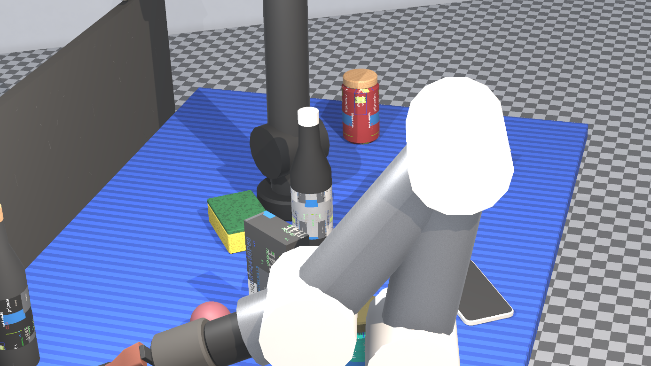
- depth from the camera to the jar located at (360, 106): 2.13 m
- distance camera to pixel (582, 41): 5.07 m
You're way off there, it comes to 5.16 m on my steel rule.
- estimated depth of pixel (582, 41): 5.16 m
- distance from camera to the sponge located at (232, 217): 1.9 m
